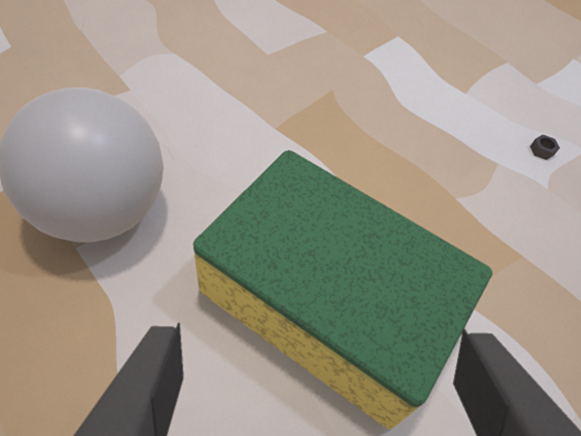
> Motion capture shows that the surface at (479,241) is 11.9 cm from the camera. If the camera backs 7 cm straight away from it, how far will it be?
18.9 cm
